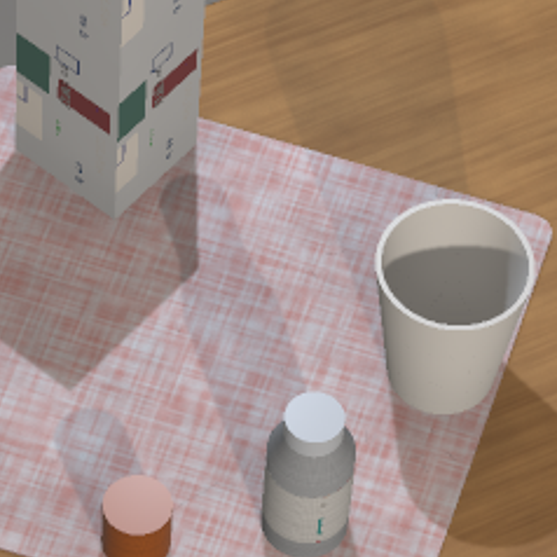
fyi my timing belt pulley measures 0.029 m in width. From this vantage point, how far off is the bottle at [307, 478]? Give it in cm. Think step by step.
Actual size ≈ 4.4 cm
Edge pixels: (264, 470), (353, 480)
Size in pixels = √((353 - 264)² + (480 - 470)²) = 90 px
Focal length ≈ 4880 px
Distance from the camera = focal length × actual size / size in pixels = 4880 × 4.4 / 90 = 238.6 cm
